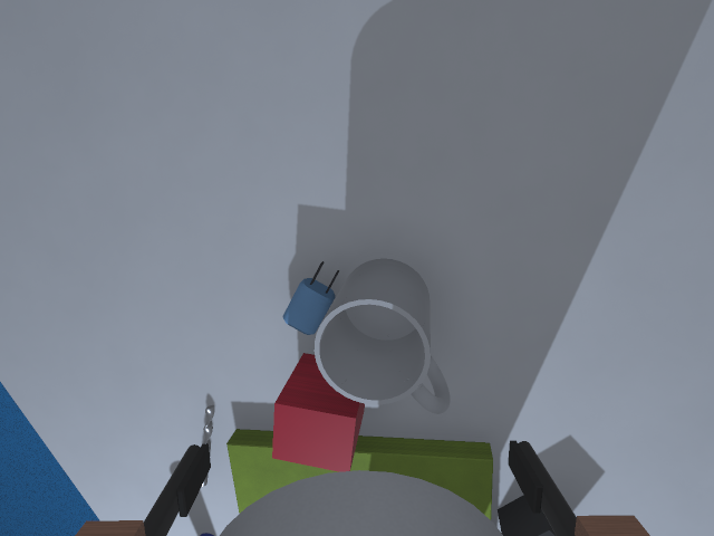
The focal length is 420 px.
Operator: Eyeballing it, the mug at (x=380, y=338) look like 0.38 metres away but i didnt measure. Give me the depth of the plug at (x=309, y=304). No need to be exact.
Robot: roughly 0.3 metres
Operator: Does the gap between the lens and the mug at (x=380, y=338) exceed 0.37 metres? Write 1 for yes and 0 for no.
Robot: 0
